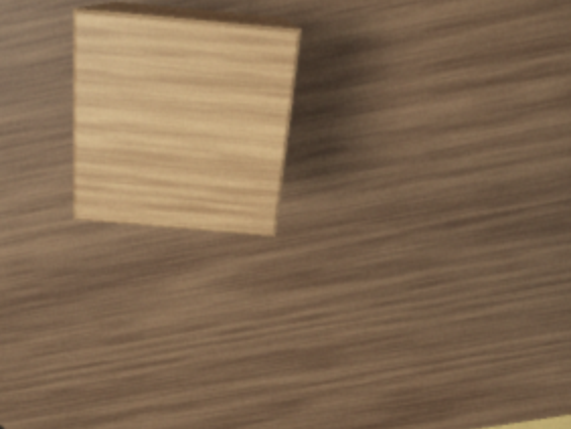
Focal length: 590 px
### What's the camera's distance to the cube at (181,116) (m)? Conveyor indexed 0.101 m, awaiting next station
Approximately 0.155 m.

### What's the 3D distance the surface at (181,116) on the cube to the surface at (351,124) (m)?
Looks like 0.083 m.

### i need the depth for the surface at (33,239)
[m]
Its depth is about 0.226 m.

